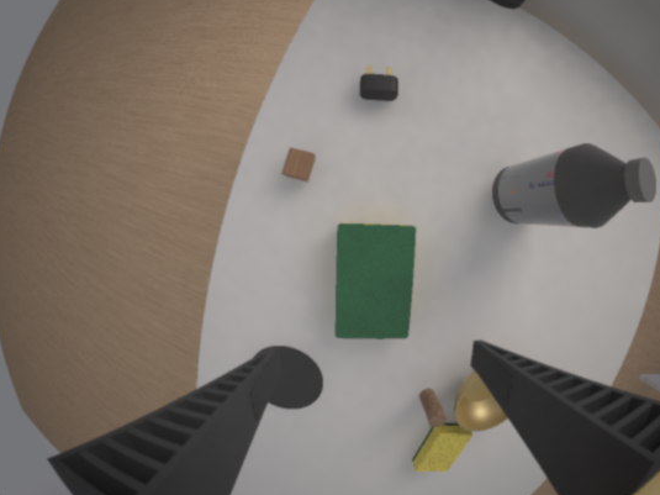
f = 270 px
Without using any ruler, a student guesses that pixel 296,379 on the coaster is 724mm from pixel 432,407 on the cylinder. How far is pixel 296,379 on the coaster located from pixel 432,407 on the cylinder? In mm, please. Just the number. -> 161
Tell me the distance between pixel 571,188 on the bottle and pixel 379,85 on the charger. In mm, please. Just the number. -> 201
